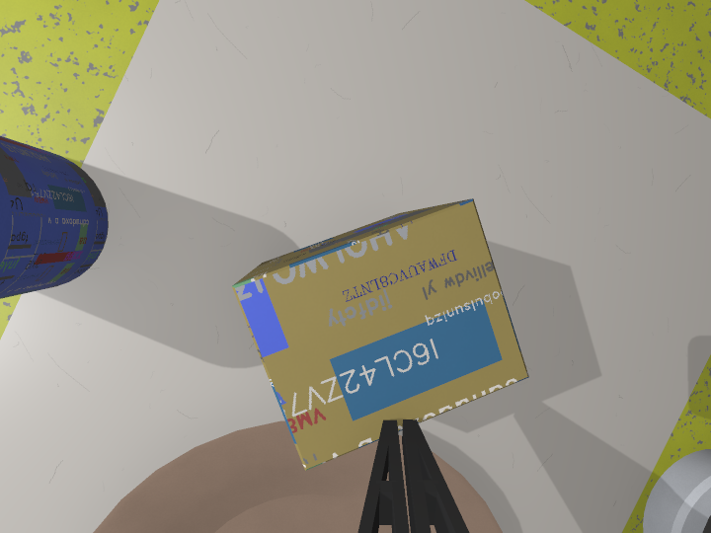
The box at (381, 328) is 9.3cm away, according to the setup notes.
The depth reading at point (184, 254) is 15.6cm.
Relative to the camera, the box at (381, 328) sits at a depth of 9.3cm.
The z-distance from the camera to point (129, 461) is 15.9cm.
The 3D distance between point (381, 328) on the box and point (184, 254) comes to 9.7cm.
